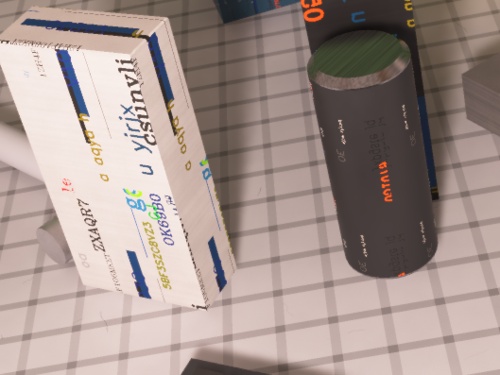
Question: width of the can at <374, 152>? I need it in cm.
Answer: ~5.1 centimetres

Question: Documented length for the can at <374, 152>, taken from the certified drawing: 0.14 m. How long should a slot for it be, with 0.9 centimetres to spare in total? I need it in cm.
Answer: 14.9 centimetres

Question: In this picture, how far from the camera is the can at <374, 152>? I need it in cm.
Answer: ~62.3 centimetres

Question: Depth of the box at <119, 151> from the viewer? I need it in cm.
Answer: ~63.4 centimetres

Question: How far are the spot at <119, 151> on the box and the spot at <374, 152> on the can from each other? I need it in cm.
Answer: ~13.3 centimetres

